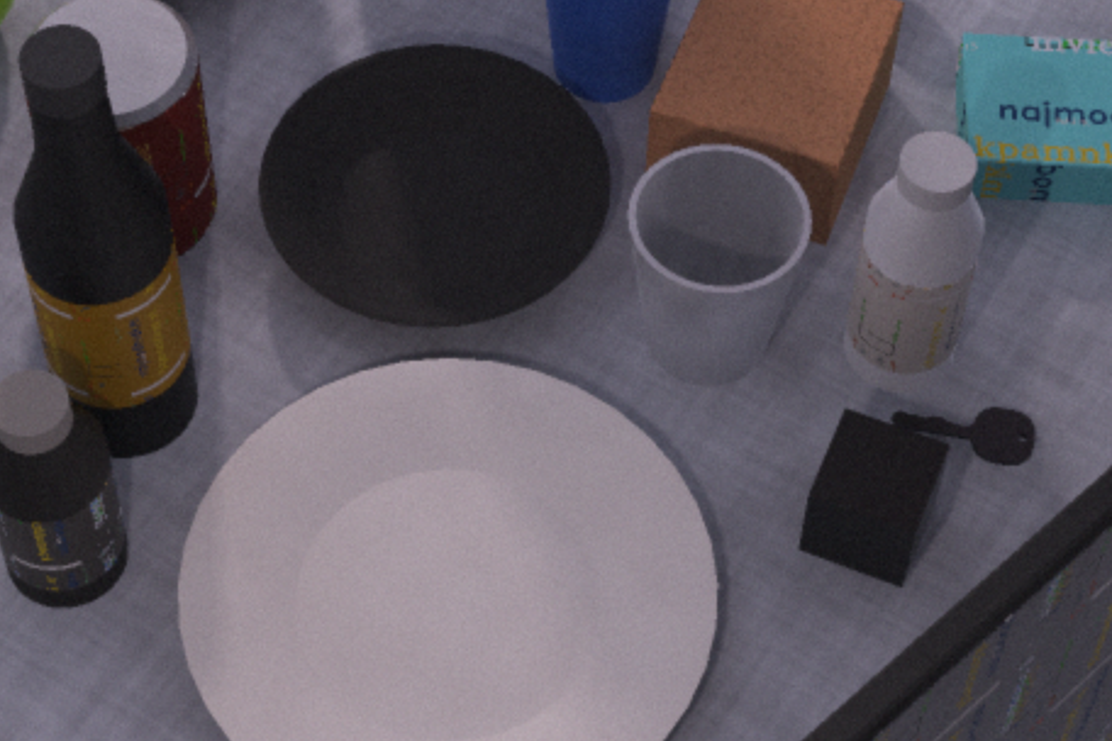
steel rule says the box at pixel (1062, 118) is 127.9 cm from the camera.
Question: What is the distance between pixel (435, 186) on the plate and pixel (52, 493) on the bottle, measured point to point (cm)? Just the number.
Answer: 27.1

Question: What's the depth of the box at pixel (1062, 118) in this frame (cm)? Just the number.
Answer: 127.9

